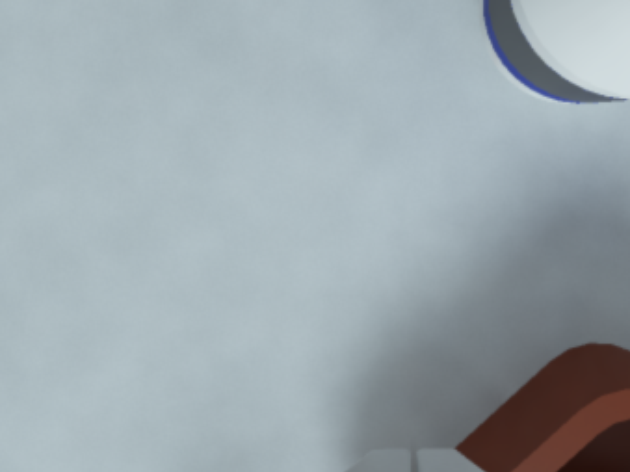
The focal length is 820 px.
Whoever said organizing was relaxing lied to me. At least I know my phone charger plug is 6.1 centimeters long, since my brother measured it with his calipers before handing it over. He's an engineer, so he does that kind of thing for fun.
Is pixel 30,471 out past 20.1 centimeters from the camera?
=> yep
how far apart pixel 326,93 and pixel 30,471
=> approximately 14.8 centimeters
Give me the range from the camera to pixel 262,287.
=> approximately 25.3 centimeters
